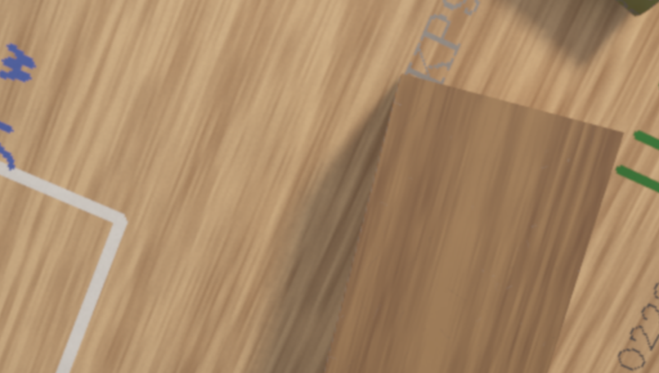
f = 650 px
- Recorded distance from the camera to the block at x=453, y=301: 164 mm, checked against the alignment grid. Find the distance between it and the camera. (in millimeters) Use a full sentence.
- The distance from the camera to the block at x=453, y=301 is 164 mm.
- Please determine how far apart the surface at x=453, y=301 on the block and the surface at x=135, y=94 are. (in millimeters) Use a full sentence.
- Going straight from the surface at x=453, y=301 on the block to the surface at x=135, y=94 covers 119 mm.
